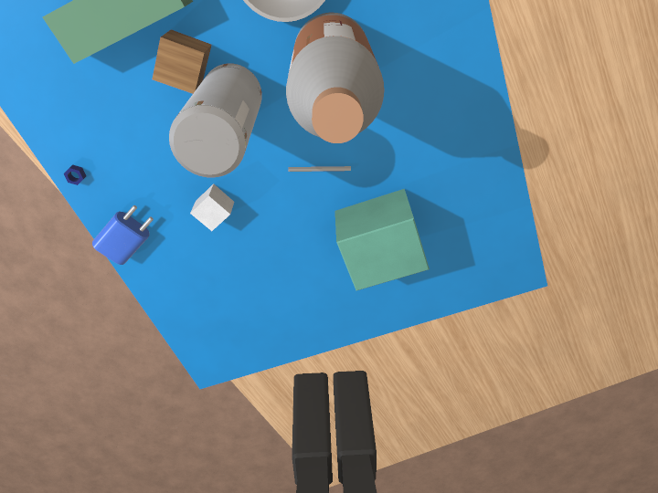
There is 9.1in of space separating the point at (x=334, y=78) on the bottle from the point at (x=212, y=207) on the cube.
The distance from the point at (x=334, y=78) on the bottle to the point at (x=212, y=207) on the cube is 9.1in.
